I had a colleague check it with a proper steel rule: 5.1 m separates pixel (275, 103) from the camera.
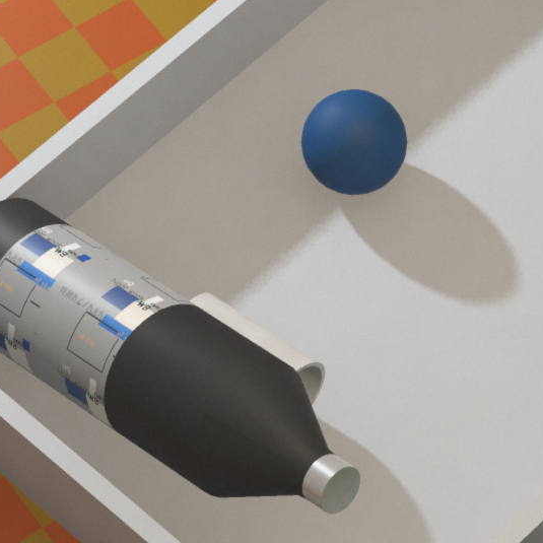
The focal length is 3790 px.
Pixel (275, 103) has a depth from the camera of 5.1 m.
